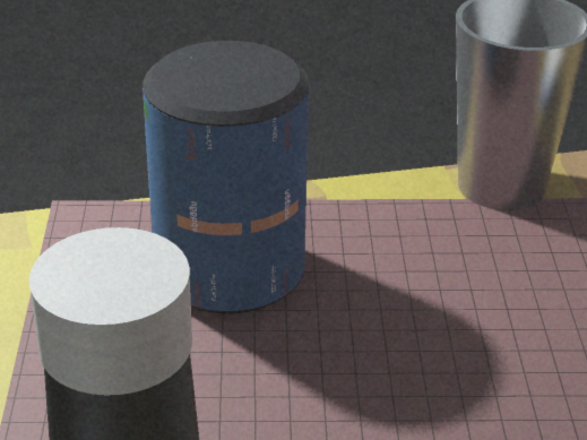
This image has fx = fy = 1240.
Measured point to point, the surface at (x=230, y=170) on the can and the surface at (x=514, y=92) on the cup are 16.1 cm apart.
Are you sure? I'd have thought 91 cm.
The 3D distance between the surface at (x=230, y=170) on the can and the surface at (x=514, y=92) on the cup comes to 16.1 cm.
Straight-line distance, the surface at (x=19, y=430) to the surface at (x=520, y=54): 29.1 cm.
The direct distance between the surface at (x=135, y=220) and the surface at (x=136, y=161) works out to 142.3 cm.
